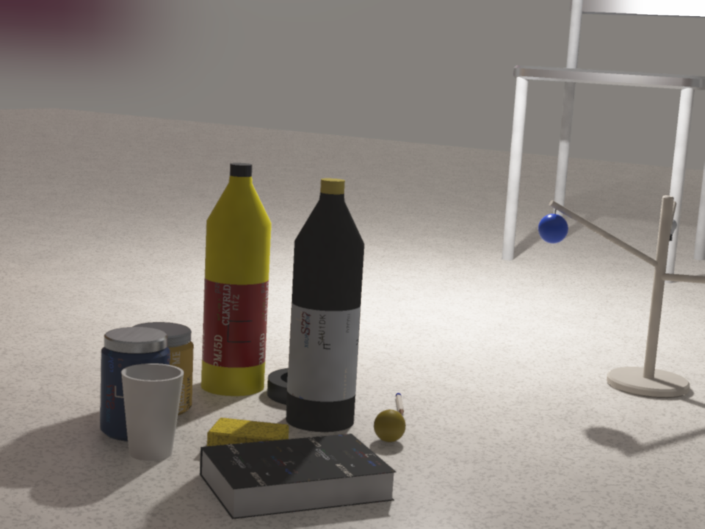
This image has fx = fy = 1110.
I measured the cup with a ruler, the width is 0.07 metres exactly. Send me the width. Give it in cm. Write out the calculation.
Actual size = 7.0 cm (given)
No estimate is needed, so the answer is 7.0 cm.
